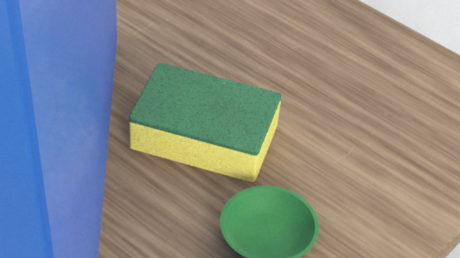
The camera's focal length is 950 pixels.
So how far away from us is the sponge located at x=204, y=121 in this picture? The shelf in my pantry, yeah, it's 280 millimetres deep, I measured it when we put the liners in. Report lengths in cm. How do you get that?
Physical size ≈ 8.2 cm
Edge pixels: (190, 164), (215, 76)
Size in the image = sqrt((215 - 190)^2 + (164 - 76)^2) = 91 px
Depth = focal length * physical size / size in the image = 950 * 8.2 / 91 = 85.6 cm
